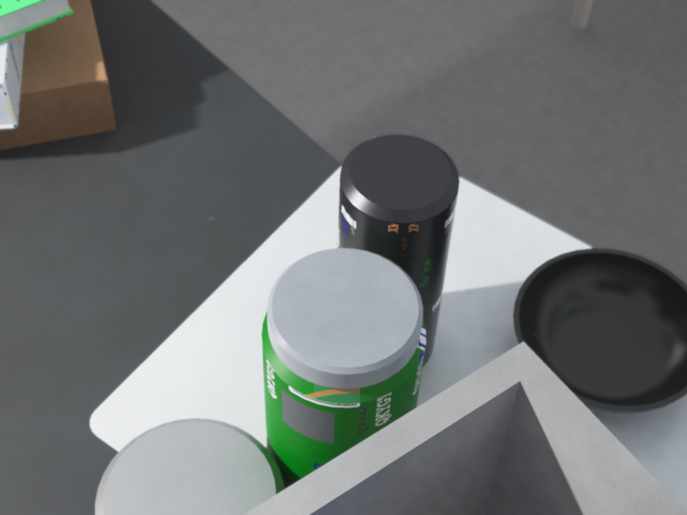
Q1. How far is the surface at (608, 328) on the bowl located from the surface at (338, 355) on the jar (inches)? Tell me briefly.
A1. My estimate is 8 inches.

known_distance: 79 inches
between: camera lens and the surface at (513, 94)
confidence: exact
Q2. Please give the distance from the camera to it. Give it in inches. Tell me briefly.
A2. No need to estimate: it's 79 inches.

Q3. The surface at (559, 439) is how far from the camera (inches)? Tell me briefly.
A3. That's 18 inches.

